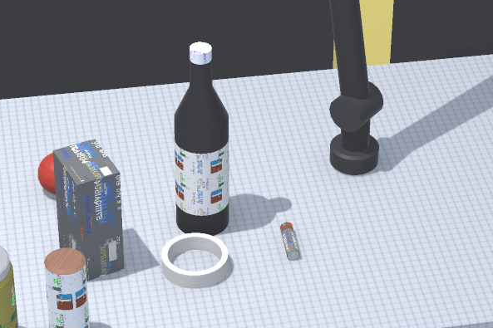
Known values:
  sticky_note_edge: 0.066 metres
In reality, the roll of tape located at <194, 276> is 0.09 metres wide.
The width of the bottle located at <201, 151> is 0.07 metres.
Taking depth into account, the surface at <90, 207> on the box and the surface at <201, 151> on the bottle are 0.18 metres apart.
